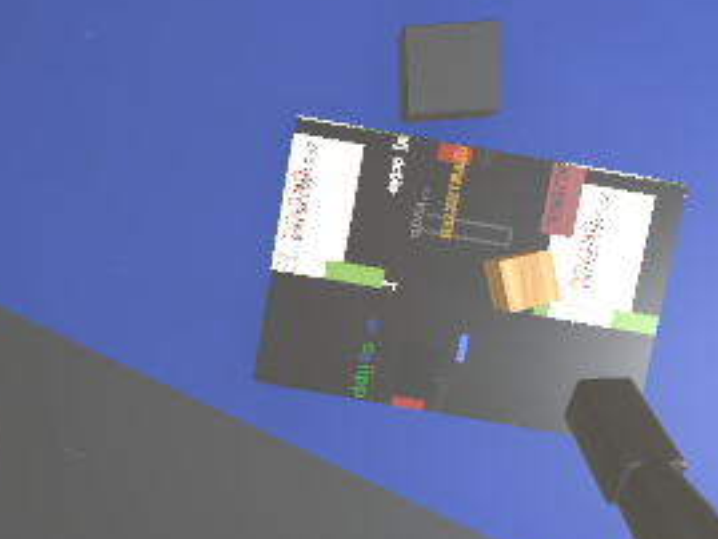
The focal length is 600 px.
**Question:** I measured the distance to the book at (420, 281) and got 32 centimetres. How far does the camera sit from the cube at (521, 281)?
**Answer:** 29.9 centimetres.

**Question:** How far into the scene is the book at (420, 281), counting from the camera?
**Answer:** 32 centimetres.

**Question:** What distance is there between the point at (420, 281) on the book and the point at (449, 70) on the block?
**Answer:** 10.5 centimetres.

